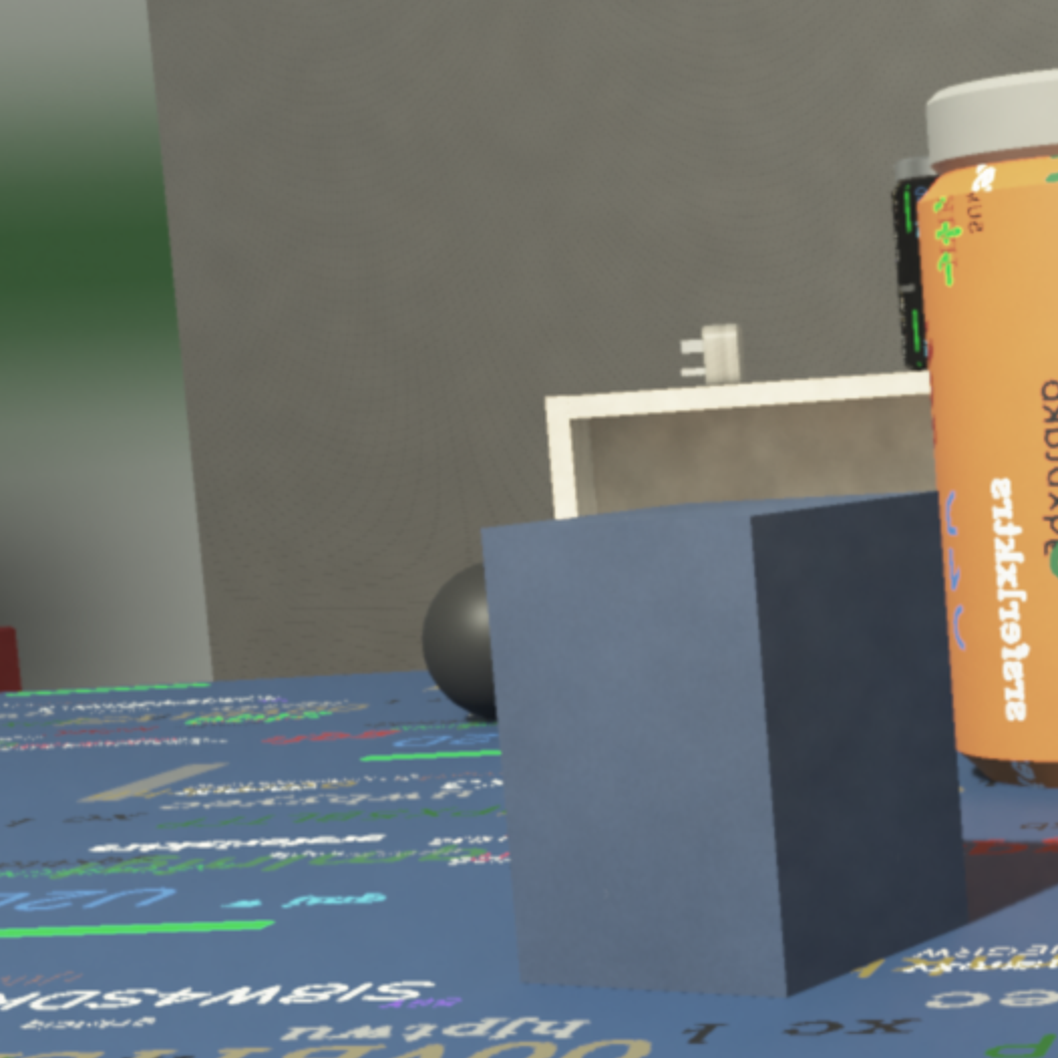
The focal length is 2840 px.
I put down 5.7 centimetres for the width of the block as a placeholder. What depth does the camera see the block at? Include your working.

Actual size: about 6.2 cm
Endpoints: (501, 766), (955, 735)
Size in the image = sqrt((955 - 501)^2 + (766 - 735)^2) = 455 px
Depth = focal length * actual size / size in the image = 2840 * 6.2 / 455 = 38.7 cm
